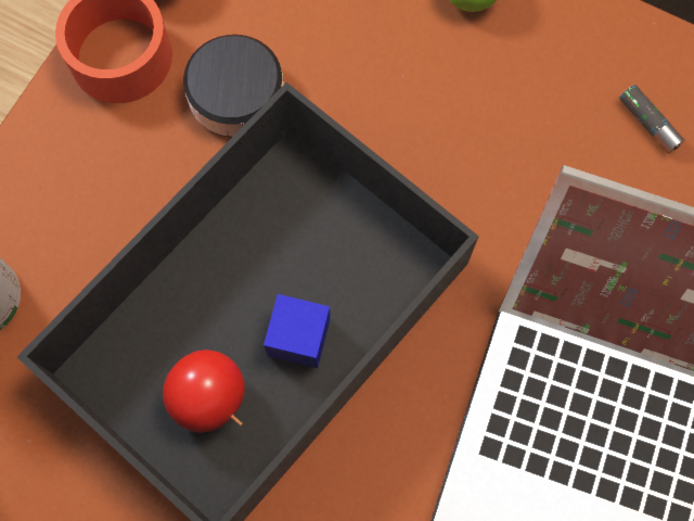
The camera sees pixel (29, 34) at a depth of 170 cm.
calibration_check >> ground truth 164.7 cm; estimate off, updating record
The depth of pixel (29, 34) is 164.7 cm.
